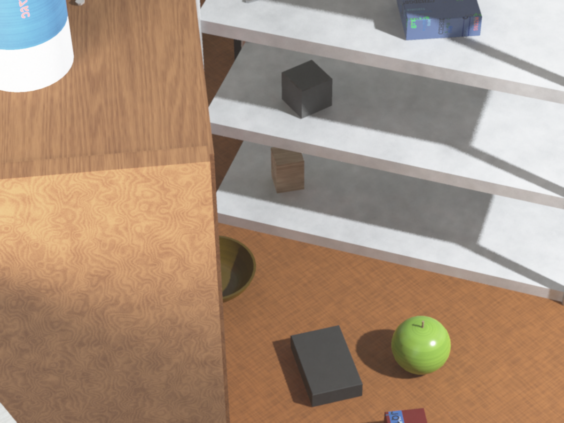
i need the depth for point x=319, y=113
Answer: 171.1 centimeters
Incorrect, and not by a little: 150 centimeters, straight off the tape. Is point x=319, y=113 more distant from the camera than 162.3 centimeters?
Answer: Nope
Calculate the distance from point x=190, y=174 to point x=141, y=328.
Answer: 15 centimeters
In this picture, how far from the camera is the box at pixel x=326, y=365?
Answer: 142.1 centimeters
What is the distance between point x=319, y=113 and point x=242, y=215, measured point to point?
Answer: 15.8 centimeters
